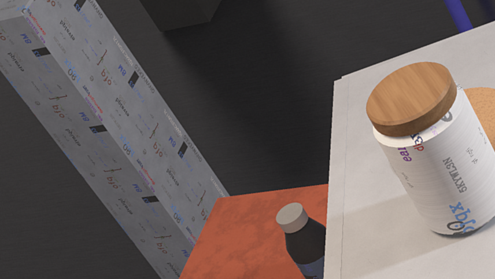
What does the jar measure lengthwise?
5 in
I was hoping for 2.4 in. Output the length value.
5 in
